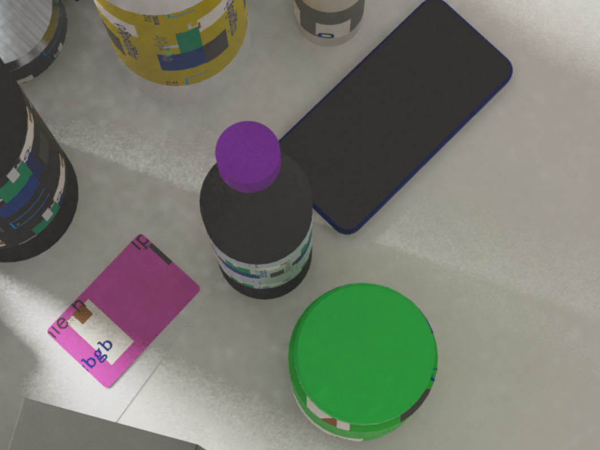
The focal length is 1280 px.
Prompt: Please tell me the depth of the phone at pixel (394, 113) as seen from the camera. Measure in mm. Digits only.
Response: 823

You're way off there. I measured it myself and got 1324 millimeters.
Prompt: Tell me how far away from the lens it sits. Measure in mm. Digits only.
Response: 1324

